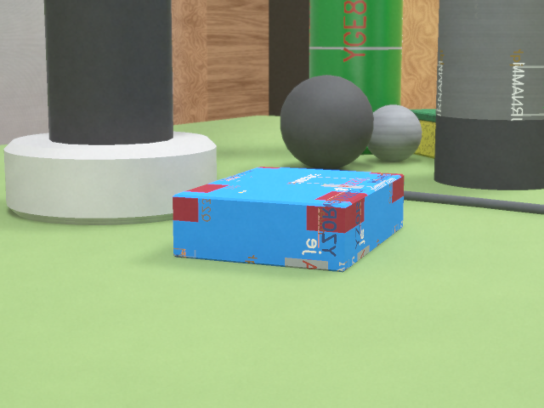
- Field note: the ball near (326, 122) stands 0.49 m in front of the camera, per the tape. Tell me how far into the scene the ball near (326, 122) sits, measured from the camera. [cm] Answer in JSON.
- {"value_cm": 49}
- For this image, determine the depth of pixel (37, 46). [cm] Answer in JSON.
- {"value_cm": 83.6}
